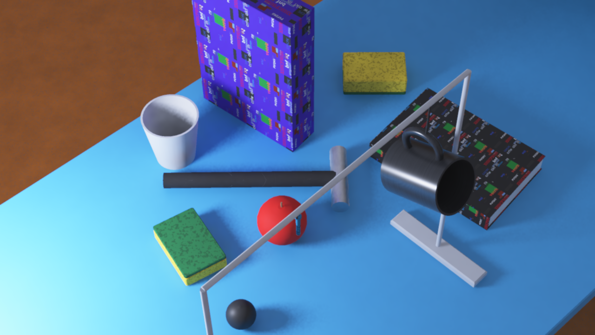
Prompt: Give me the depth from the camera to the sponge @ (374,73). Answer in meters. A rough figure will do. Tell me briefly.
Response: 1.7 metres.

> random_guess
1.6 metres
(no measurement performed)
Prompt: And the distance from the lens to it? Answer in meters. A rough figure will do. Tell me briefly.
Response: Roughly 1.7 metres.

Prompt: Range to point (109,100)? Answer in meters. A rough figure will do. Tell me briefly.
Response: It's about 2.5 metres away.

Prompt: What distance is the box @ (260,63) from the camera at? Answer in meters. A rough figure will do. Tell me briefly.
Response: That's 1.5 metres.

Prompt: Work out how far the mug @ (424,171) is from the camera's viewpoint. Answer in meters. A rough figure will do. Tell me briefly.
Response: The camera is 1.2 metres from the mug @ (424,171).

